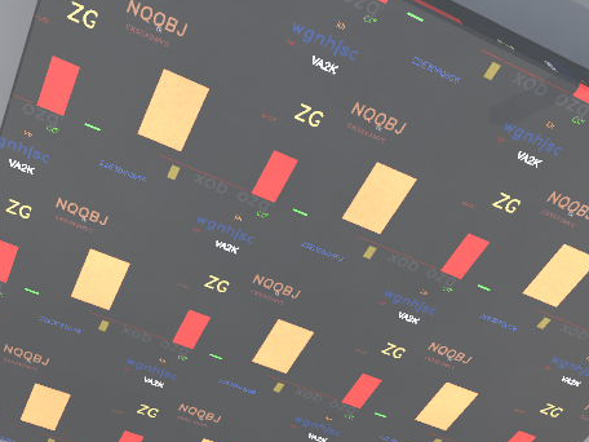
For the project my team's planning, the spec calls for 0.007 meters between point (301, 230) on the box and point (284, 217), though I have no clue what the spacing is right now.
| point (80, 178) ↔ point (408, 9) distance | 0.085 meters. |
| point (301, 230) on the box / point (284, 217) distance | 0.006 meters. |
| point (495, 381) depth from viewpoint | 0.206 meters. |
